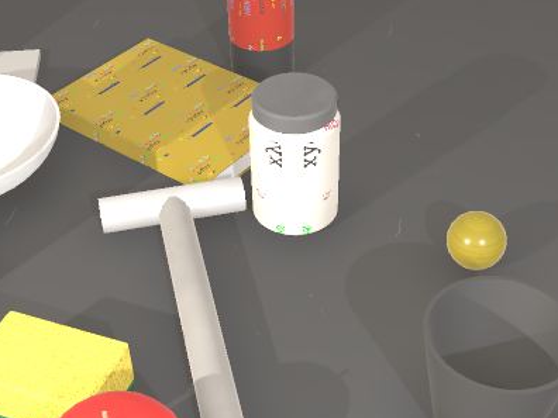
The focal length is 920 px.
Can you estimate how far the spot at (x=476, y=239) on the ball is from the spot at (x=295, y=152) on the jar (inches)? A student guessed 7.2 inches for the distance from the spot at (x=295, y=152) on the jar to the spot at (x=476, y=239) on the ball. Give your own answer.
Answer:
Approx. 5.6 inches
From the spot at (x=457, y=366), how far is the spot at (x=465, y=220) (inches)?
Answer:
Approx. 4.7 inches
